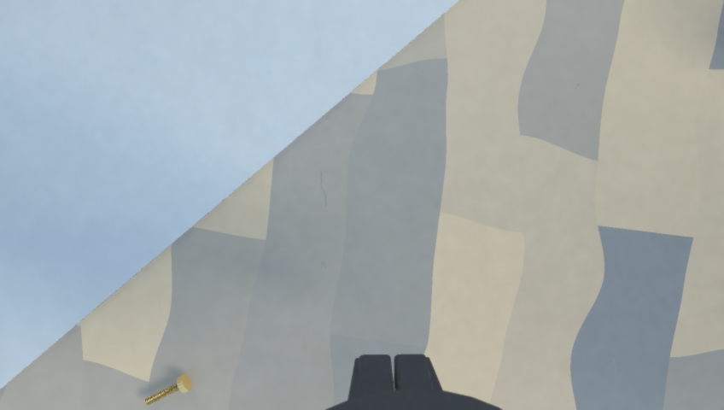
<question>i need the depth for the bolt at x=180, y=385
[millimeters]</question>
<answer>The camera is 194 mm from the bolt at x=180, y=385.</answer>
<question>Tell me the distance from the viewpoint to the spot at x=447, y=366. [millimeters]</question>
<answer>Roughly 199 mm from the viewpoint.</answer>
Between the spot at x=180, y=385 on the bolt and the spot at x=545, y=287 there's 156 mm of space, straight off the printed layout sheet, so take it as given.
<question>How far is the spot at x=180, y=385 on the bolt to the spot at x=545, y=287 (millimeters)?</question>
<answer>156 mm, as you mentioned.</answer>
